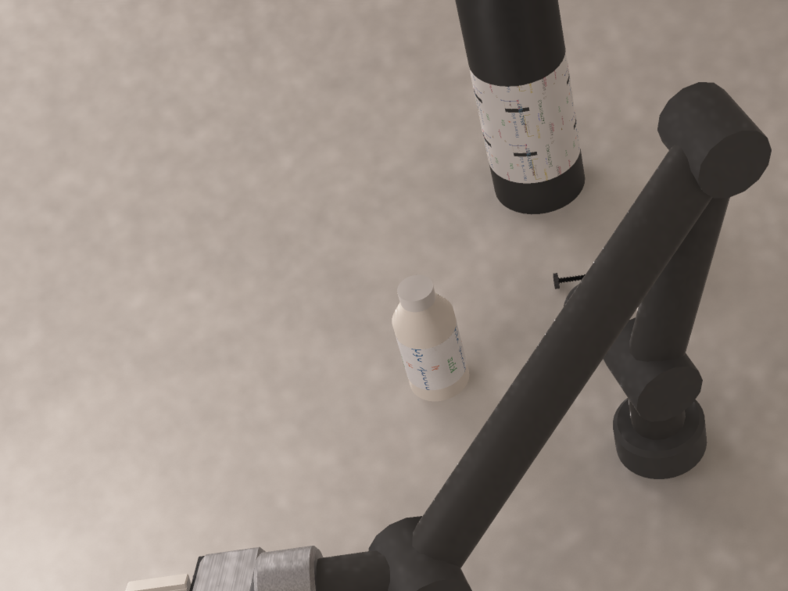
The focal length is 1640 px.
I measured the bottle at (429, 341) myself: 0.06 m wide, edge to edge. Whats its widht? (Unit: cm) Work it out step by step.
Real size = 6.0 cm (your figure)
Answer: 6.0 cm
